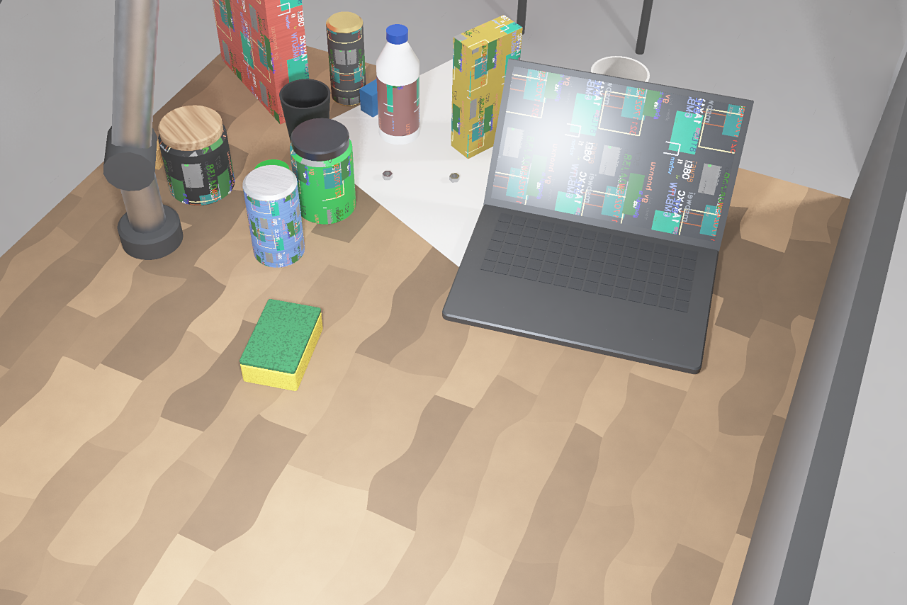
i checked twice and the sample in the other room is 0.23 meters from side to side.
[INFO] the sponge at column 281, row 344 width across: 0.07 meters
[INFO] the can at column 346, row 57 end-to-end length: 0.14 meters
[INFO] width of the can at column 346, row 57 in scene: 0.05 meters
